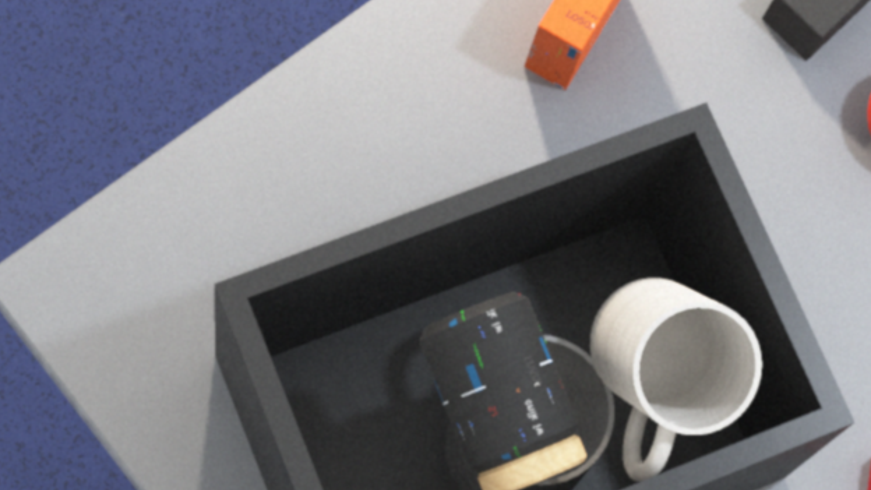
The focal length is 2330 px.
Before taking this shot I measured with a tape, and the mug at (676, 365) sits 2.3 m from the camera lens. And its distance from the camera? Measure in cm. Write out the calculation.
Depth = 230.0 cm, as given
No estimate is needed, so the answer is 230.0 cm.
